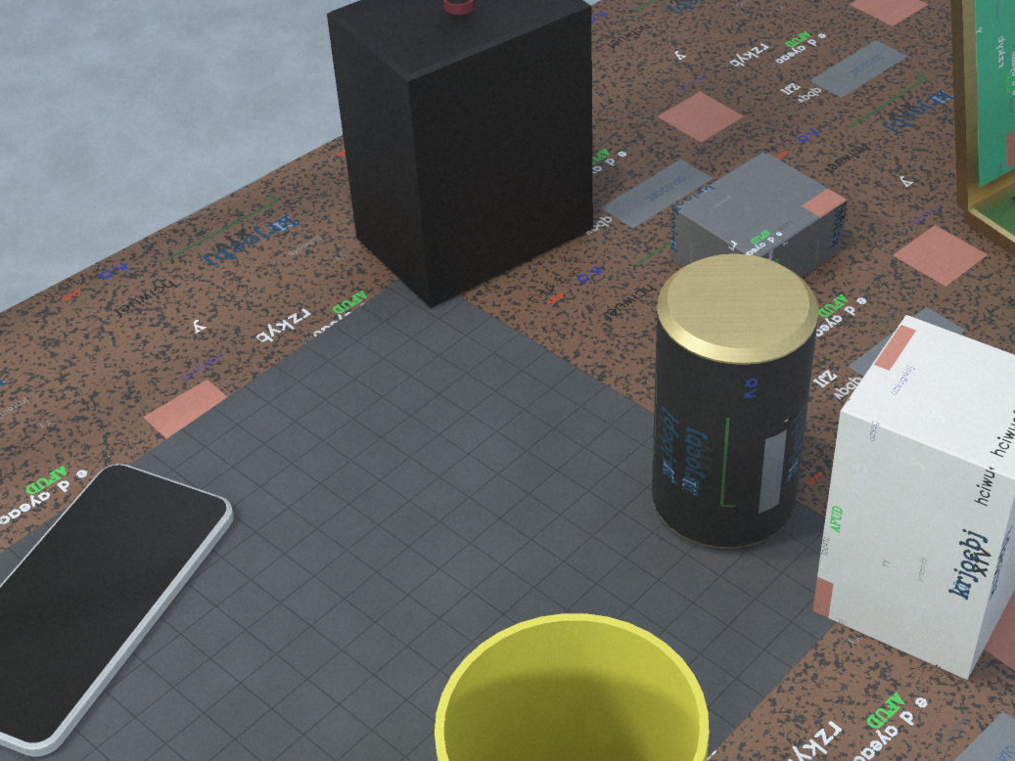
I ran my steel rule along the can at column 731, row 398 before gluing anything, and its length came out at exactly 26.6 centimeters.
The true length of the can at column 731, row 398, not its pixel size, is 26.6 centimeters.
